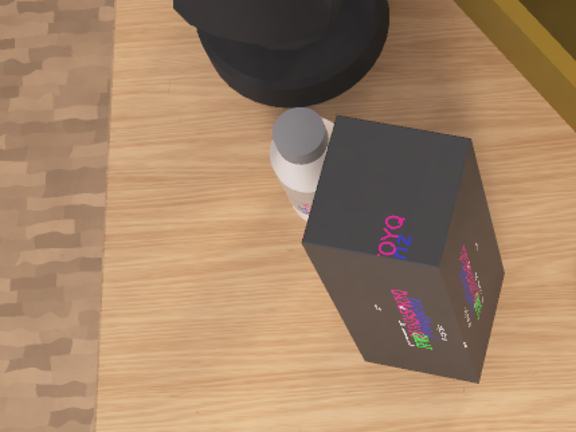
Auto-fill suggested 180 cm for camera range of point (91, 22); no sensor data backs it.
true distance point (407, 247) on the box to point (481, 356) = 19.3 cm
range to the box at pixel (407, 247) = 90 cm
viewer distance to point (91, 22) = 205.1 cm
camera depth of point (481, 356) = 107.3 cm
